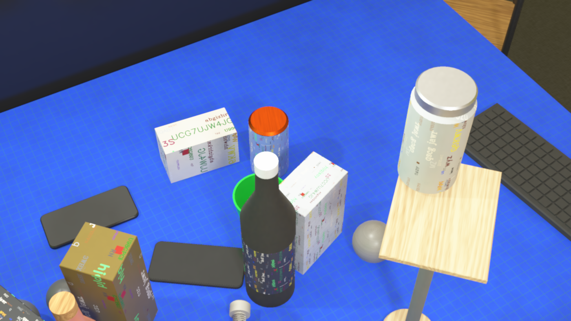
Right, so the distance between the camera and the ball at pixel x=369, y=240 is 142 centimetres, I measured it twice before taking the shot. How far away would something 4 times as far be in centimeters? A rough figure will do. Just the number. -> 568
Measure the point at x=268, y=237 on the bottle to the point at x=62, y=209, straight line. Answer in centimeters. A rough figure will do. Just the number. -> 55
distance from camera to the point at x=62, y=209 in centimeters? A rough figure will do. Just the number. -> 155
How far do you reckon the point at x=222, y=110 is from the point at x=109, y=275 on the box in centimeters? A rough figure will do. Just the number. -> 56
